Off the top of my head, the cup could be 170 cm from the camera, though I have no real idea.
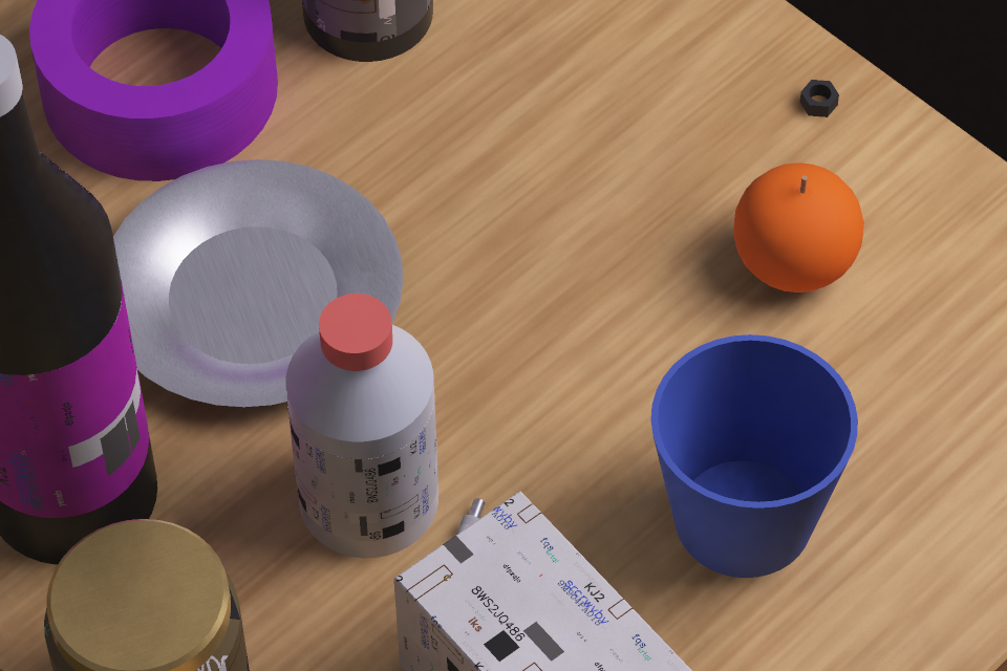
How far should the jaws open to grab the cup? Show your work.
Depth ≈ 132.1 cm
Endpoints: (651, 406), (830, 494)
Apparent size = sqrt((830 - 651)^2 + (494 - 406)^2) = 199 px
Focal length ≈ 3140 px
True size = depth * apparent size / focal length = 132.1 * 199 / 3140 = 8.4 cm
